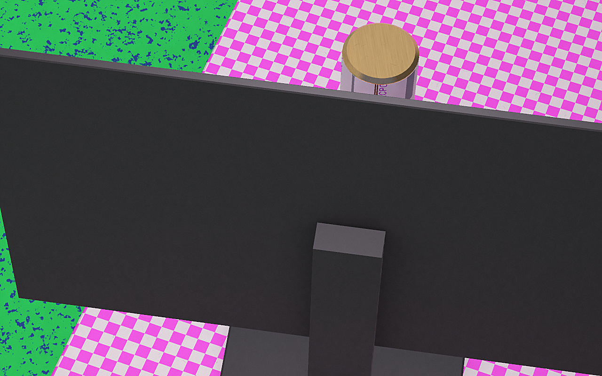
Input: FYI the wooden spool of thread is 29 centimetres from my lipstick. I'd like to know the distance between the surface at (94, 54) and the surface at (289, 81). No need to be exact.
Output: ~123 centimetres
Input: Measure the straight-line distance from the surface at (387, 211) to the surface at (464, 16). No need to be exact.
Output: ~55 centimetres
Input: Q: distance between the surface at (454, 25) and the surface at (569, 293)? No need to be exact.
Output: ~50 centimetres
